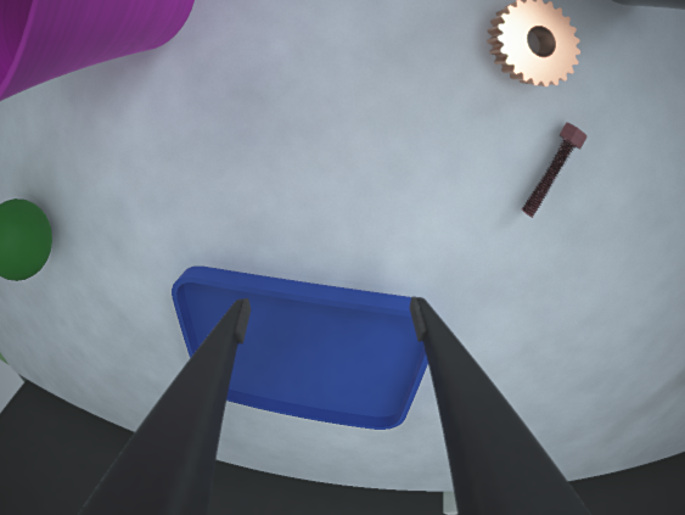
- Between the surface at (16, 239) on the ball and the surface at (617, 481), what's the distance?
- 32 in
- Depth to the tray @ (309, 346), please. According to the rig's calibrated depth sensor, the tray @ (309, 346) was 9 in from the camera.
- 9 in
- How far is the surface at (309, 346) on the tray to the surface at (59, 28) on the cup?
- 9 in
